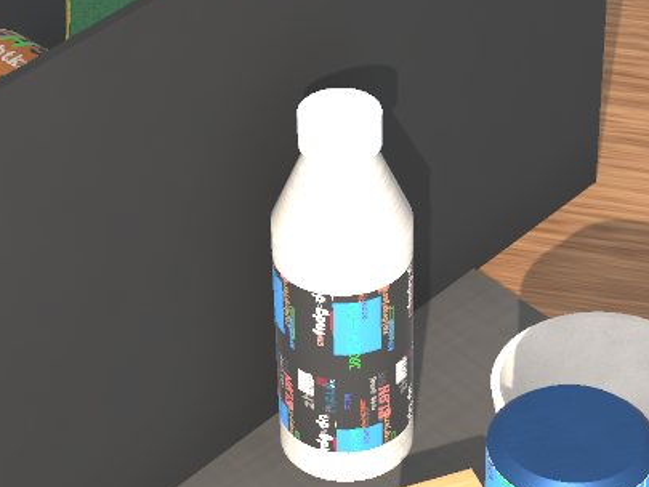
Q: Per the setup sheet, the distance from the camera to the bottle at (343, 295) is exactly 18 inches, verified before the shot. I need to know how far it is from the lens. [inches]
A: 18 inches
